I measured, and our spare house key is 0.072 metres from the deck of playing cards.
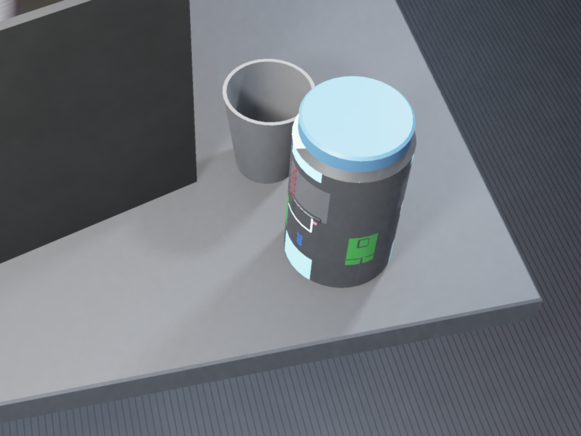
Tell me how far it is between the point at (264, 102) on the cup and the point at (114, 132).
Roughly 0.152 metres.

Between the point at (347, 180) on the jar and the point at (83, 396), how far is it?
Roughly 0.25 metres in a straight line.

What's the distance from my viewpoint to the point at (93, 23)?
I'd estimate 0.617 metres.

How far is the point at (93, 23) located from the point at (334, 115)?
approx 0.171 metres

